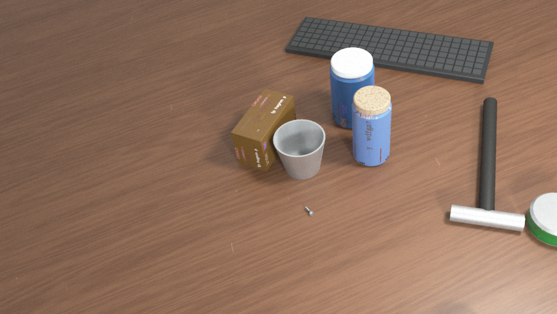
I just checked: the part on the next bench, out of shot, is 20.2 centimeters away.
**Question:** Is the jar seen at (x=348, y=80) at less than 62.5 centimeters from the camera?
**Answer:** Nope

